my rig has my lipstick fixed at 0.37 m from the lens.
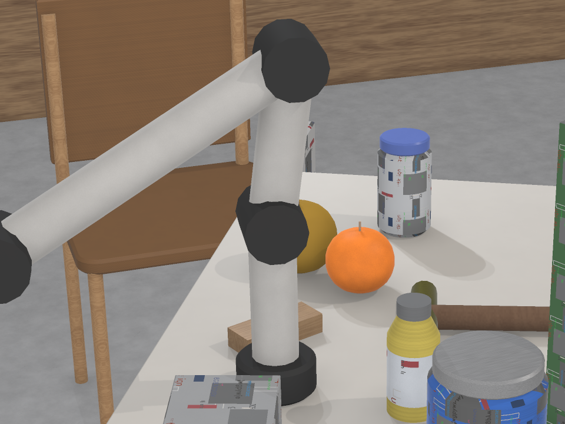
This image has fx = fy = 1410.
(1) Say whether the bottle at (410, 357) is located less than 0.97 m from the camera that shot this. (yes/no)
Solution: No
